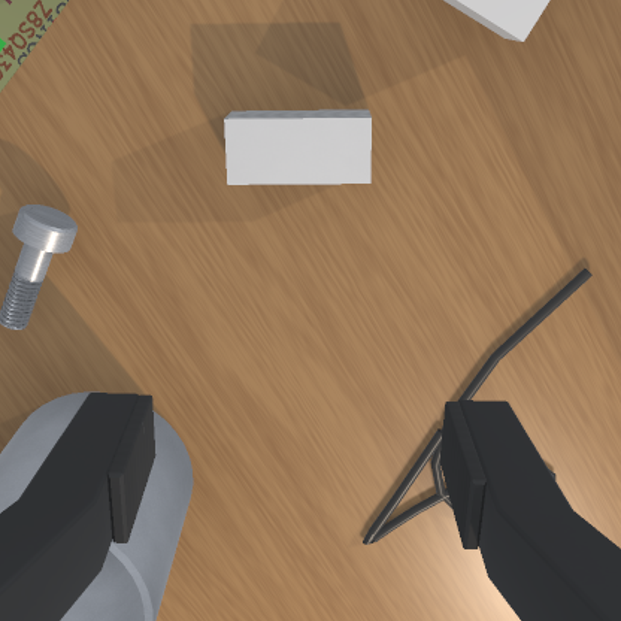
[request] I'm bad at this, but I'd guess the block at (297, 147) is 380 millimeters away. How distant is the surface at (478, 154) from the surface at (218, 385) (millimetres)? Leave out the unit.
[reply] 146
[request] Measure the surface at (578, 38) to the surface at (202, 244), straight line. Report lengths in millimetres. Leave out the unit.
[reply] 165
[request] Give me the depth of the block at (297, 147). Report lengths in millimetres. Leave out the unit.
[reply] 288
